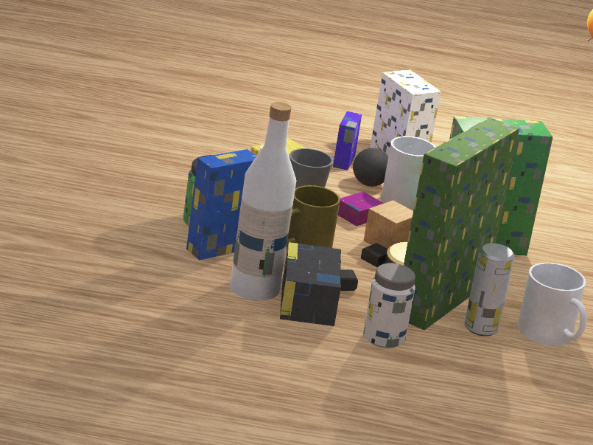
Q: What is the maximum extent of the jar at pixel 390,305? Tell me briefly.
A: It comes to about 0.12 metres.
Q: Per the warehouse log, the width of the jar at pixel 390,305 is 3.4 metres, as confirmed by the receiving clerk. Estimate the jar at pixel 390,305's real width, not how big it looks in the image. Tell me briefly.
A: About 0.06 metres, going by the photo. Is 3.4 metres a typo?
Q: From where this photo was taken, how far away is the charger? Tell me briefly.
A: Roughly 2.68 metres.
